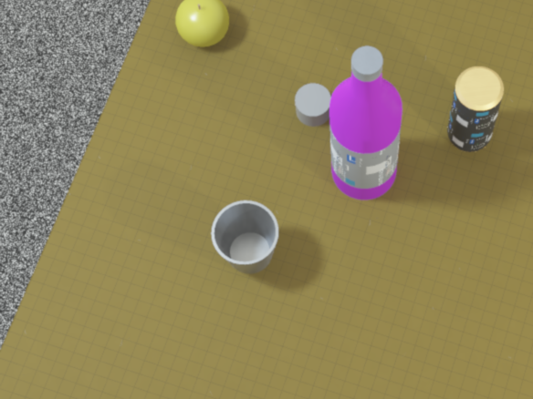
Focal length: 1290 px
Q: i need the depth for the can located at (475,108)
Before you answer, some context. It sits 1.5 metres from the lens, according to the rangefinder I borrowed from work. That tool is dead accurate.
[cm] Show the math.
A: Distance ≈ 150.0 cm (given)
Answer: 150.0 cm
